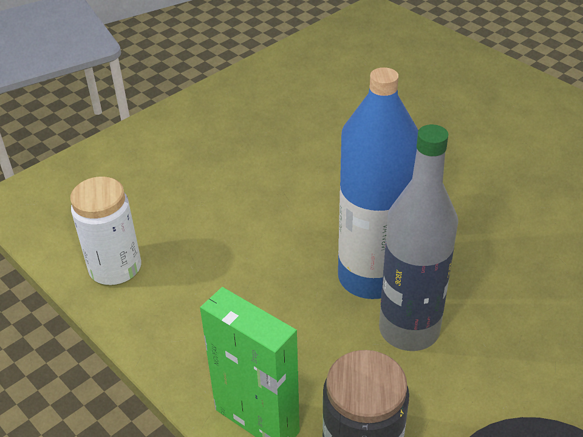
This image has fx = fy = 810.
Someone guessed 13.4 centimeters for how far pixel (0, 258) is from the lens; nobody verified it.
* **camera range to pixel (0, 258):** 239 centimeters.
